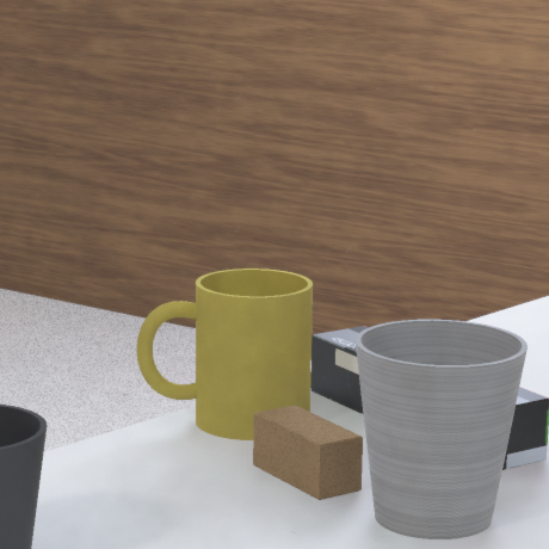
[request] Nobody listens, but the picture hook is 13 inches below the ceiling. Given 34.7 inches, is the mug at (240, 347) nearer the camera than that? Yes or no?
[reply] no
